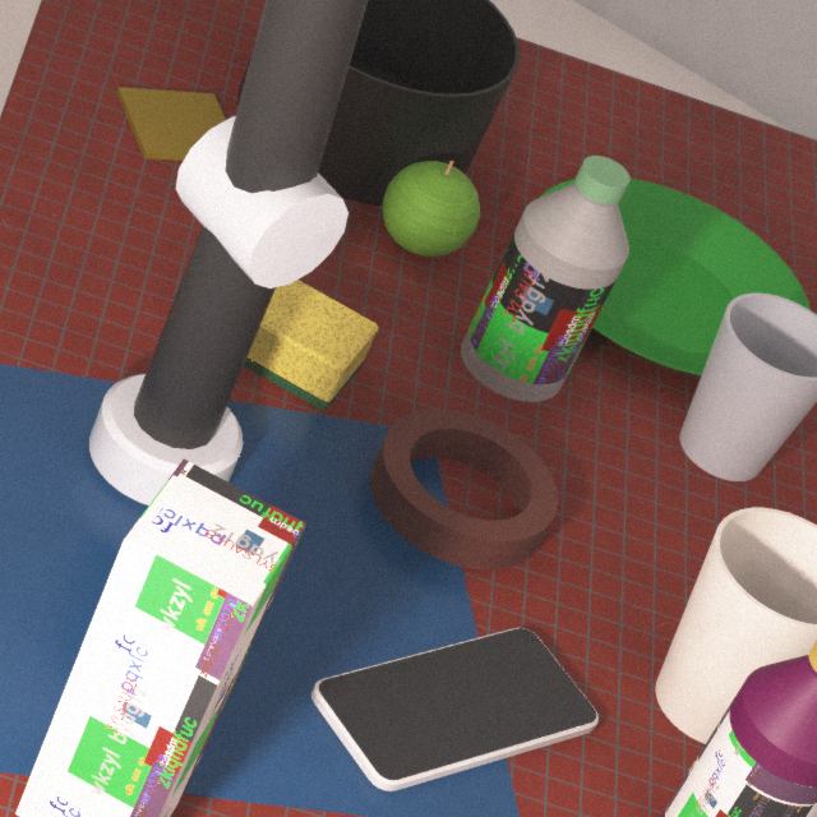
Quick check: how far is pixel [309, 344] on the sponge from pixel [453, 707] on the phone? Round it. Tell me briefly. About 0.3m, straight-line.
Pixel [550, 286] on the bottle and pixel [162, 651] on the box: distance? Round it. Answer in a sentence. I'd say 0.5m.
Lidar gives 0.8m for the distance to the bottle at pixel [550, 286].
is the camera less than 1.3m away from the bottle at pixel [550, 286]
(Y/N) Y
